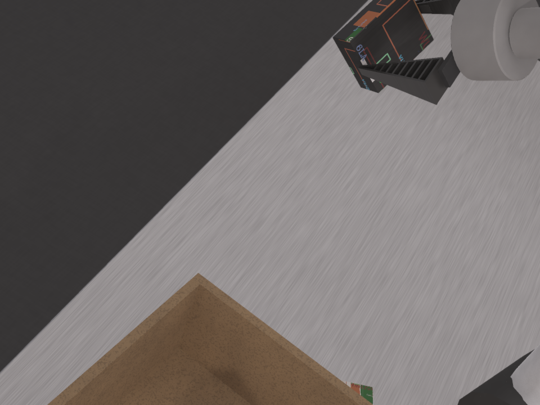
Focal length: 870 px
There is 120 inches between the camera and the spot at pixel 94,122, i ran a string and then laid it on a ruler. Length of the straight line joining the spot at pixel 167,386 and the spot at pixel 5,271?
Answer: 57 inches
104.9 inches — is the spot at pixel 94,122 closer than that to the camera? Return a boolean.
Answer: false
